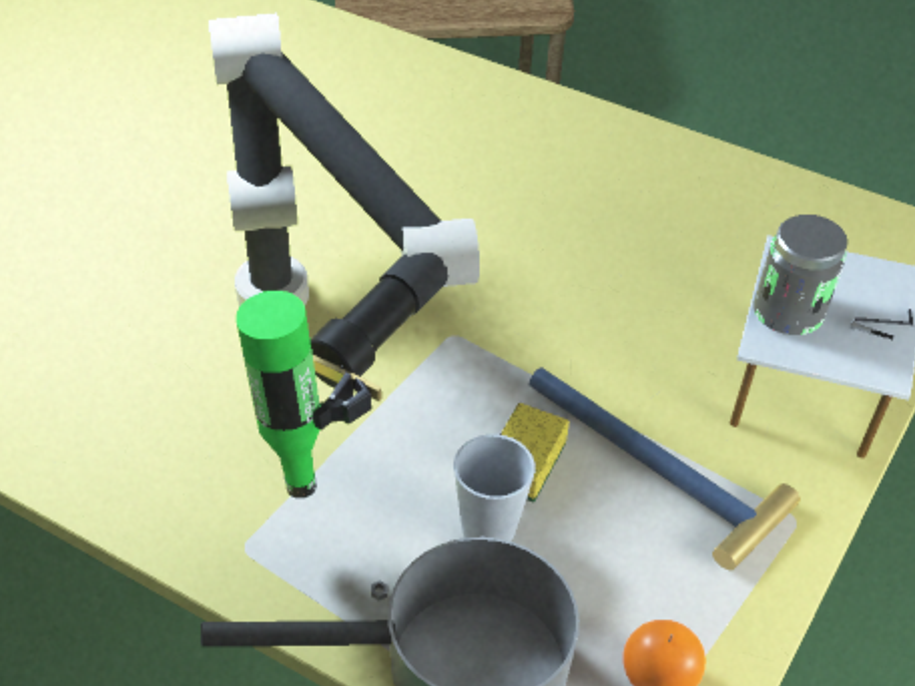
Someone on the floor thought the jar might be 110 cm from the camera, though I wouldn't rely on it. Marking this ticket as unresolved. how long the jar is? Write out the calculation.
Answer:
Depth ≈ 132.8 cm
Edge pixels: (781, 332), (819, 218)
Span in the image = √((819 - 781)² + (332 - 218)²) = 120 px
Focal length ≈ 1360 px
Physical span = depth · span in the image / focal length = 132.8 · 120 / 1360 = 11.7 cm
